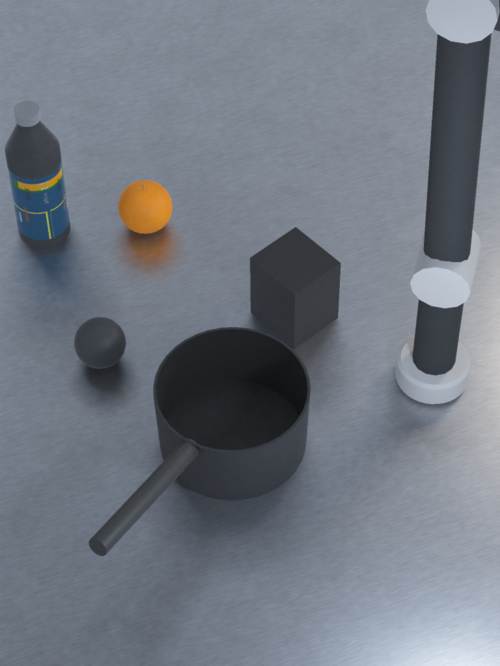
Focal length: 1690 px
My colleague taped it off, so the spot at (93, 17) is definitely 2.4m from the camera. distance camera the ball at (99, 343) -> 1.96m.
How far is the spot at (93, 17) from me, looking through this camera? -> 2.4m.
